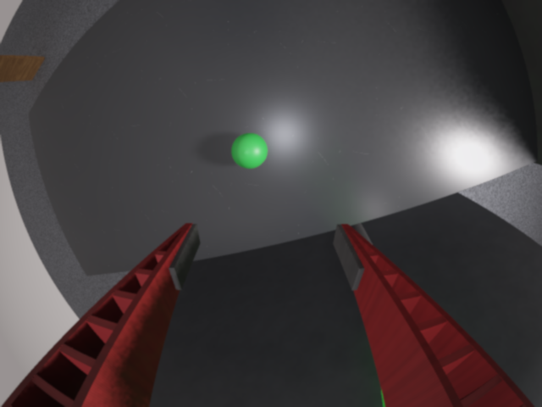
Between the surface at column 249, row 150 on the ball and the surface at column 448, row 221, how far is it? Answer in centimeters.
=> 89.8 cm.
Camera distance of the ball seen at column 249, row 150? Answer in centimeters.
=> 36.5 cm.
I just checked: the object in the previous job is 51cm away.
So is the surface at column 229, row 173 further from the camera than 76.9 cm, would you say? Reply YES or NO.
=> NO.
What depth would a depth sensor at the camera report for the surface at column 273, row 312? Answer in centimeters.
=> 66.9 cm.
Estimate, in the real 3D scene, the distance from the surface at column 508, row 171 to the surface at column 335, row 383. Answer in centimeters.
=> 70.9 cm.
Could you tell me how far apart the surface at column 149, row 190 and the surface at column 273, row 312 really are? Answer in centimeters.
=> 53.7 cm.
